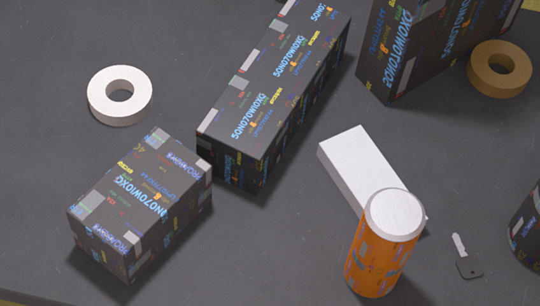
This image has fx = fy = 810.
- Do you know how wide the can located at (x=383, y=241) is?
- 5.1 cm
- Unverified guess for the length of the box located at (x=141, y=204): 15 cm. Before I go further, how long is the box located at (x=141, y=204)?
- 14.1 cm
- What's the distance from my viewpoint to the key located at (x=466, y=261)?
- 82.3 cm
